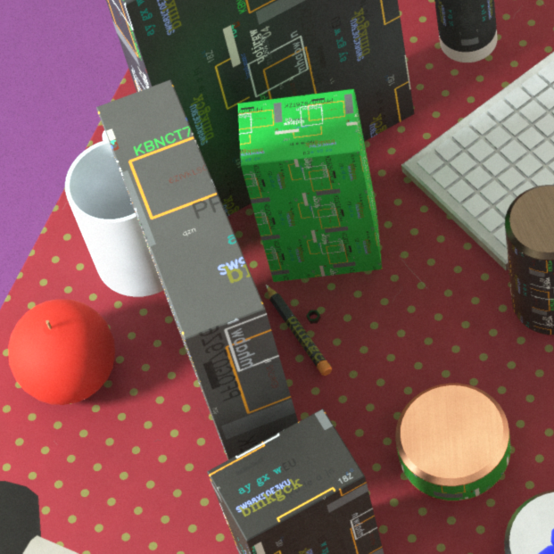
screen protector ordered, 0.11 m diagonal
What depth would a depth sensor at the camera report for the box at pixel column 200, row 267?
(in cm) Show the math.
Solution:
True size ≈ 25.8 cm
Endpoints: (135, 93), (267, 438)
Apparent size = sqrt((267 - 135)^2 + (438 - 93)^2) = 369 px
Focal length ≈ 2060 px
Depth = focal length * true size / apparent size = 2060 * 25.8 / 369 = 144.0 cm
